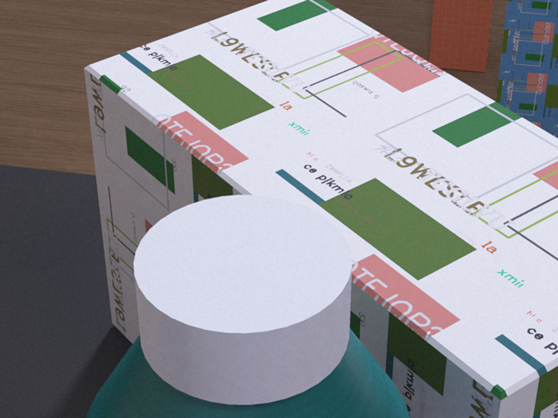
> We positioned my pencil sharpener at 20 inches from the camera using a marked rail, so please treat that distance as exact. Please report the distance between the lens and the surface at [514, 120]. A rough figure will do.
10 inches or so.
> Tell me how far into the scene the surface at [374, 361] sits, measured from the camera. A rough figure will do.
8 inches or so.
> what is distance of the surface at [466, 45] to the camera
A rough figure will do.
About 71 inches.
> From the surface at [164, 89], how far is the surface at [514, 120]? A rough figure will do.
It's about 3 inches.
